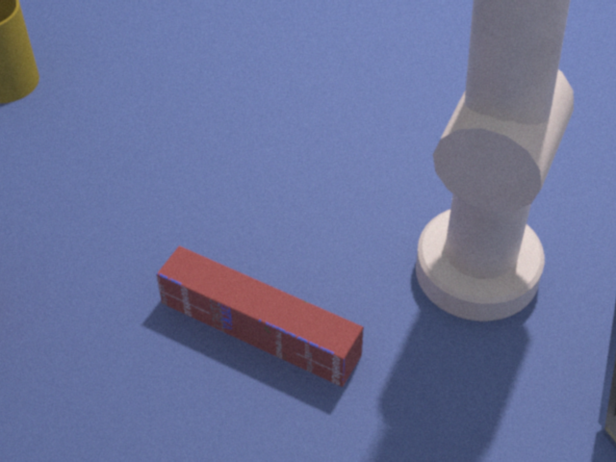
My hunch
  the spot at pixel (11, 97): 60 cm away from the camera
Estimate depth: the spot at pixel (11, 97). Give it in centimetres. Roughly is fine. 115 cm
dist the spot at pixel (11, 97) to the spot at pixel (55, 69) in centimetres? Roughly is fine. 7 cm
